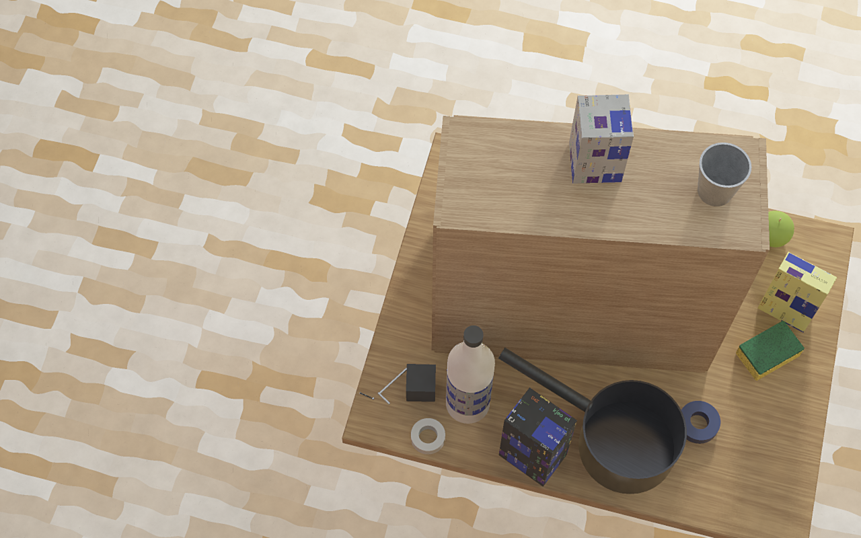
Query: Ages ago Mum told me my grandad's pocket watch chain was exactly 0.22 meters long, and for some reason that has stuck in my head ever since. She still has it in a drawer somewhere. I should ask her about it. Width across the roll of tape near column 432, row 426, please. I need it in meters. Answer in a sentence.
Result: The physical width of the roll of tape near column 432, row 426 comes out to 0.06 meters.
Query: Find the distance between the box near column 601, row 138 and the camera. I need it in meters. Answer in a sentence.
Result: The z-distance from the camera to the box near column 601, row 138 is 1.89 meters.
